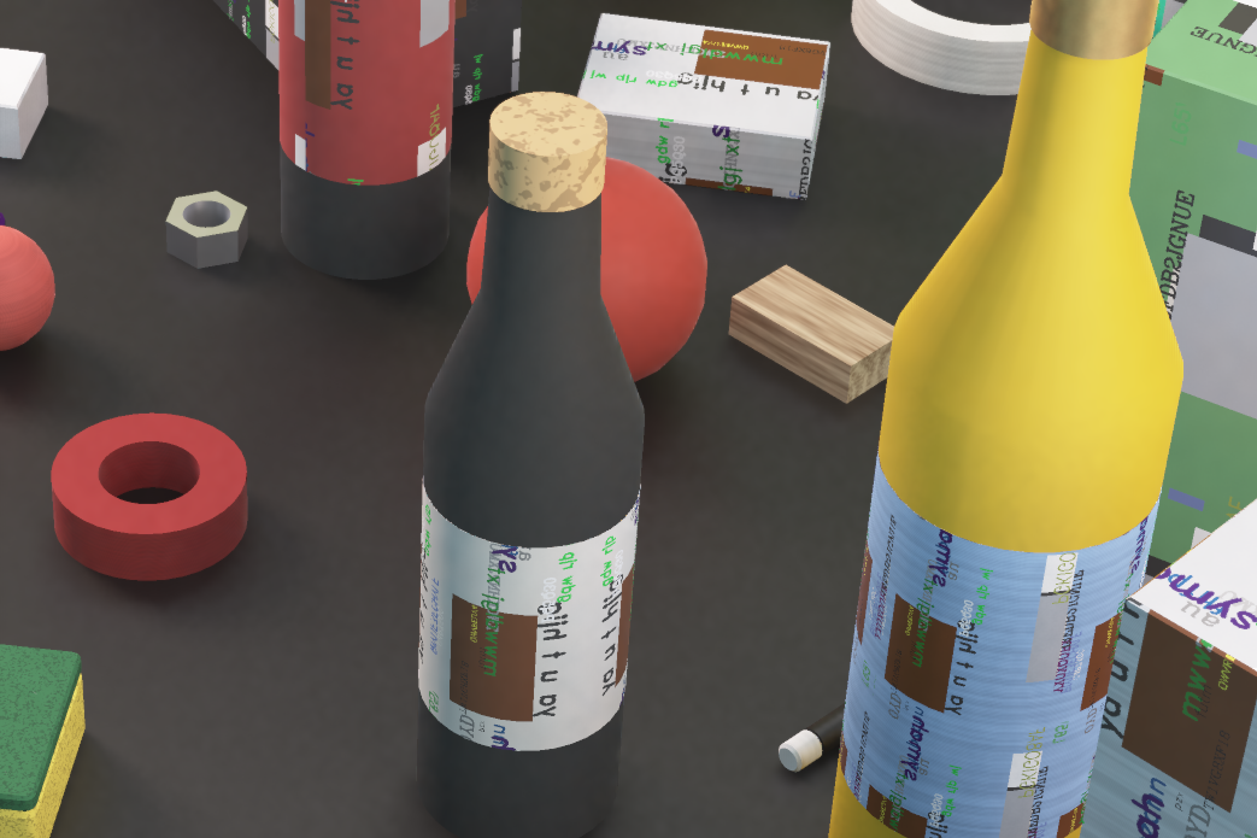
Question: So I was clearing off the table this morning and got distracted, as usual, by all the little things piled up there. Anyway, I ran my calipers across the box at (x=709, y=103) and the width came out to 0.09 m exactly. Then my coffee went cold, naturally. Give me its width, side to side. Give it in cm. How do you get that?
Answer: Real size ≈ 9.0 cm (from the question)
No estimate is needed, so the answer is 9.0 cm.
